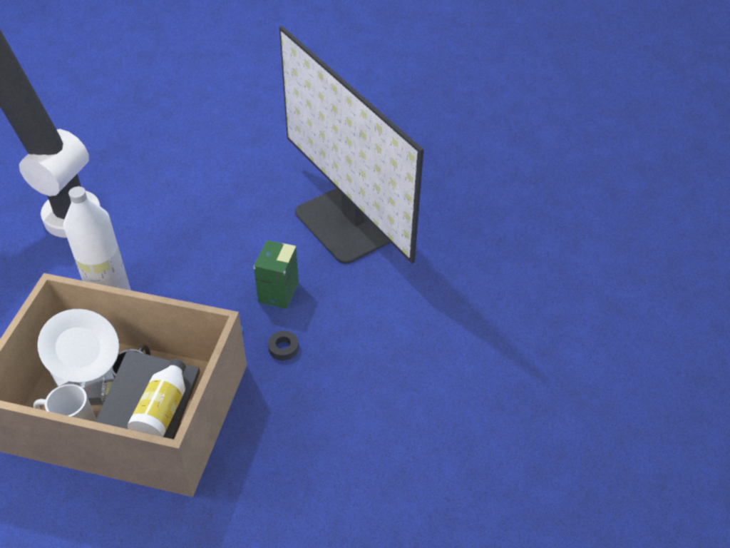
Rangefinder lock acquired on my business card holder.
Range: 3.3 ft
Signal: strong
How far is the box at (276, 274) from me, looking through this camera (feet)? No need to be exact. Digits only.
6
